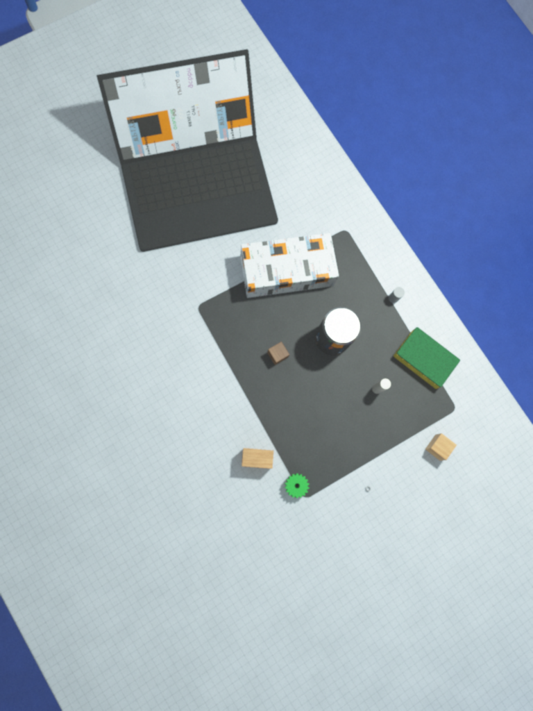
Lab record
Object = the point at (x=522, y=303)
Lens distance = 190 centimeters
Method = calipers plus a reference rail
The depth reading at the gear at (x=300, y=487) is 102.2 centimeters.
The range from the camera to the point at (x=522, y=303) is 190 centimeters.
